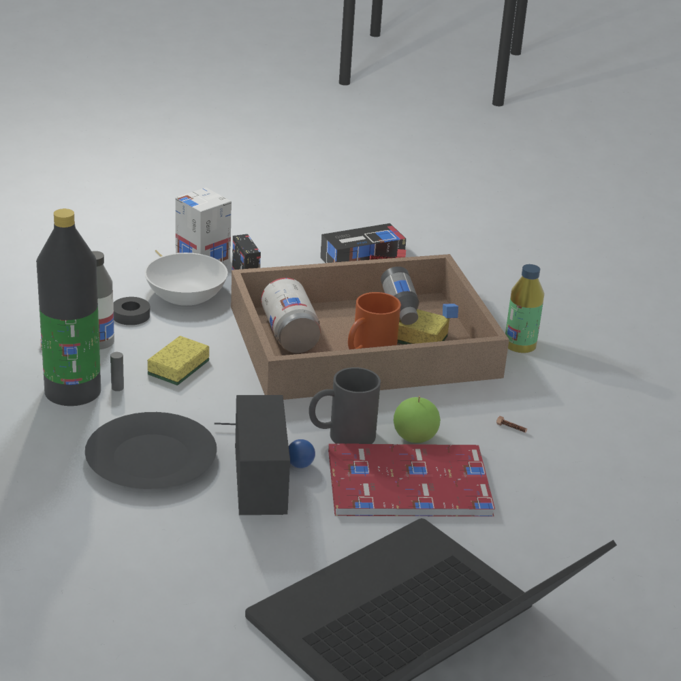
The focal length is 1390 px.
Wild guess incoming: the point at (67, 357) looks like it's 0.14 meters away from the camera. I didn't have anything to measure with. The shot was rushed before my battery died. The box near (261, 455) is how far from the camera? 1.91 meters
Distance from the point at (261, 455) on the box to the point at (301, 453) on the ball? 0.12 meters
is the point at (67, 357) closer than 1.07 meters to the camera no
